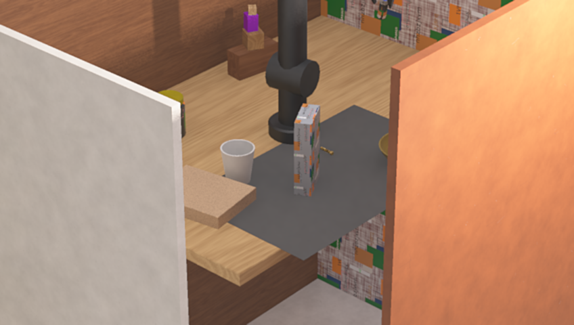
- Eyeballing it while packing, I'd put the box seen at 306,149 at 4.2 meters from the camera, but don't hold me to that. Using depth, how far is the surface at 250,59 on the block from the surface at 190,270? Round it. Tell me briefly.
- Roughly 0.6 meters in a straight line.
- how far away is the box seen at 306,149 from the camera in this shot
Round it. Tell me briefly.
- The depth is 3.2 meters.
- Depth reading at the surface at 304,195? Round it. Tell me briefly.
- Looks like 3.2 meters.
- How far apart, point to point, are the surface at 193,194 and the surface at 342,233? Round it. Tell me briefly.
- I get 0.3 meters.
